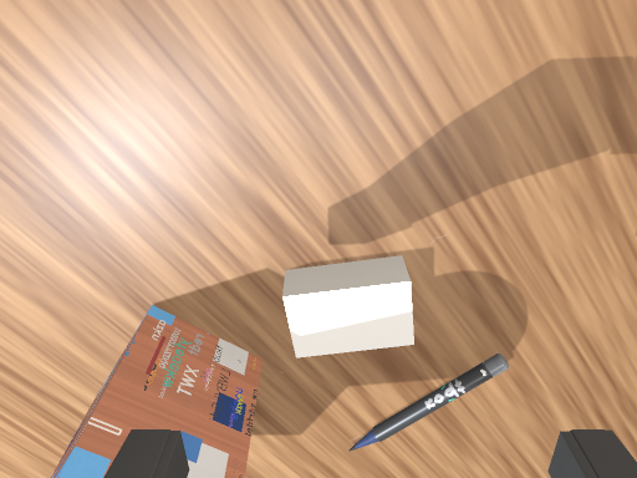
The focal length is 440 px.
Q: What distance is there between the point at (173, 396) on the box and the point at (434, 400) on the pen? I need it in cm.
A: 11.8 cm
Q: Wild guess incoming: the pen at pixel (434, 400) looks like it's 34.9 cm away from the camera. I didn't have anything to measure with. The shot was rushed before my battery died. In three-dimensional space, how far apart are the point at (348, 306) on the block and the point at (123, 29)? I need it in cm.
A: 12 cm
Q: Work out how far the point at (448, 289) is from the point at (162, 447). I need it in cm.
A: 12.7 cm
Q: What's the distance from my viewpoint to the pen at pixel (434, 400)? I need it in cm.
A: 20.7 cm
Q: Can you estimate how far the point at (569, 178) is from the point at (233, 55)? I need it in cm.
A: 12.7 cm
